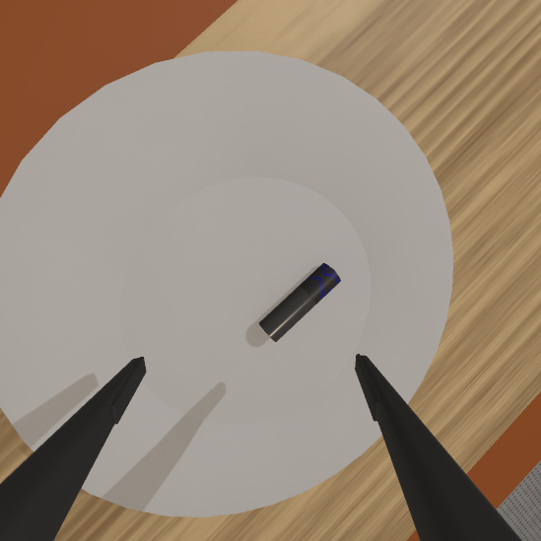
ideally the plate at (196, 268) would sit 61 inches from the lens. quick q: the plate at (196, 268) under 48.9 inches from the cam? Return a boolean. true
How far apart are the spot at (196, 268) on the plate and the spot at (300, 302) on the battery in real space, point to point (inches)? 2.3 inches
